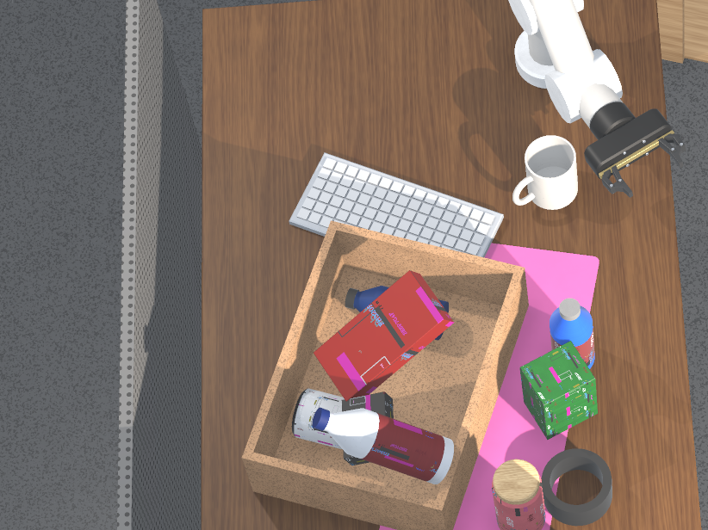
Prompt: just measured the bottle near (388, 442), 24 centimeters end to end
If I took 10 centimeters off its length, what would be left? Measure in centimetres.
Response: 14 centimeters

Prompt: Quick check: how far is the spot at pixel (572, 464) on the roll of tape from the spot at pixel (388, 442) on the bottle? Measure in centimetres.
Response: 35 centimeters

